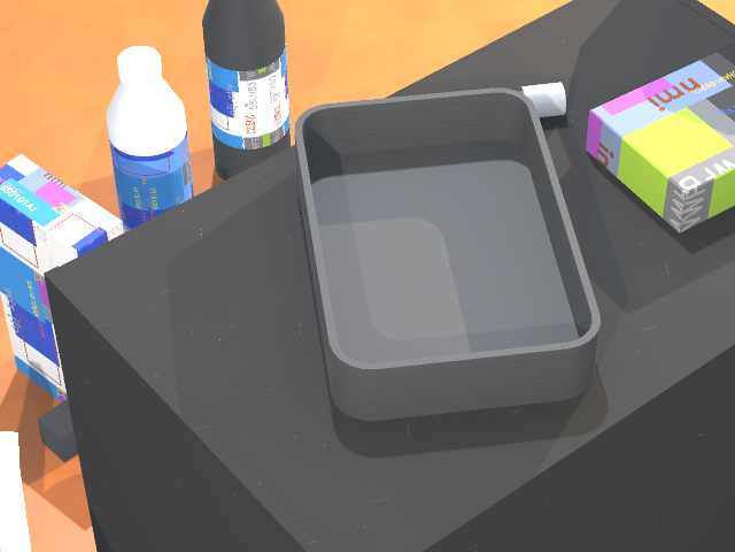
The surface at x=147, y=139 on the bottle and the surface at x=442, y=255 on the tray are 393 mm apart.
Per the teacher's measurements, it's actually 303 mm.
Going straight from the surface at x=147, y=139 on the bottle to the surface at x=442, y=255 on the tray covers 303 mm.
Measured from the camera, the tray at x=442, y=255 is 731 mm away.
